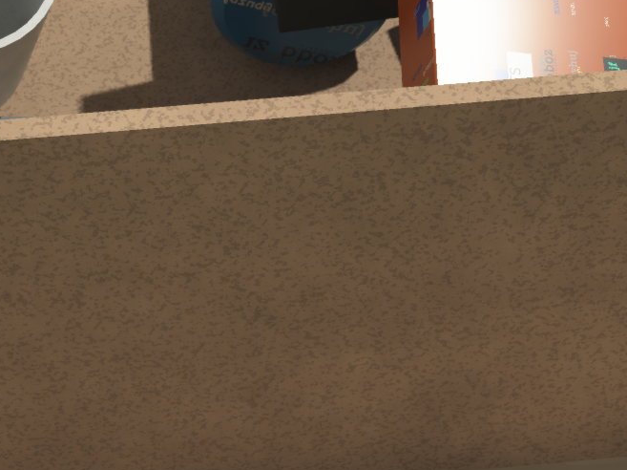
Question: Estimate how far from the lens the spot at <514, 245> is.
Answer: 56.3 centimetres

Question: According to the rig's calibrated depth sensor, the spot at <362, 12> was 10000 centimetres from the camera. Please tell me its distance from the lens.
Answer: Roughly 69.5 centimetres. The 10000 centimetres figure must have the wrong number or unit.

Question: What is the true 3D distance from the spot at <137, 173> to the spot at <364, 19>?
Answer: 21.2 centimetres

